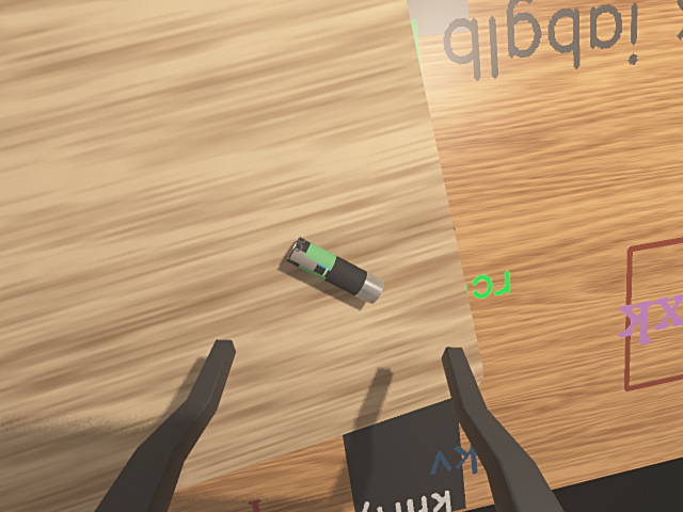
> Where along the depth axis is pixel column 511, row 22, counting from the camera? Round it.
about 16 cm
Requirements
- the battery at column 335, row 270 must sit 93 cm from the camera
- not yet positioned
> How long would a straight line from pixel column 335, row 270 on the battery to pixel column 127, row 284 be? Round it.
about 11 cm
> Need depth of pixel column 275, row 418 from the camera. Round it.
about 17 cm
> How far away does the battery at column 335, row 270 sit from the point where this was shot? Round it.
about 15 cm
